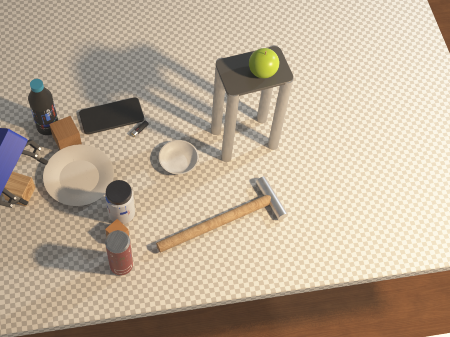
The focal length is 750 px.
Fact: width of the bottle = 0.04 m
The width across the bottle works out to 0.04 m.
